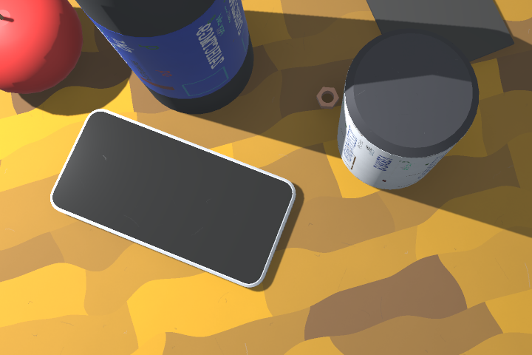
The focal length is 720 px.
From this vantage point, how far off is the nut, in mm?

About 472 millimeters.

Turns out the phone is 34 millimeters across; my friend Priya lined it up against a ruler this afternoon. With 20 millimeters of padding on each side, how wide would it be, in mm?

It works out to 74 millimeters.

